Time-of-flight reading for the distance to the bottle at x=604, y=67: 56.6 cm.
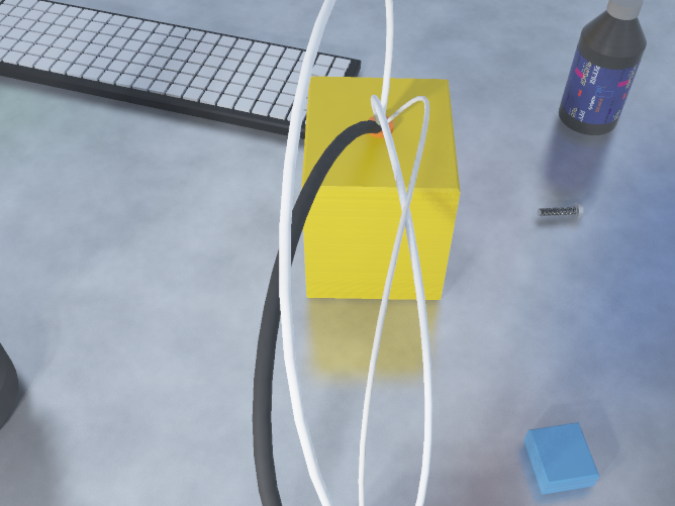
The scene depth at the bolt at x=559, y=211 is 55.1 cm.
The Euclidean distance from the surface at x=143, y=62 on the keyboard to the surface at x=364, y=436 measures 46.2 cm.
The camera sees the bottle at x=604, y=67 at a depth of 56.6 cm.
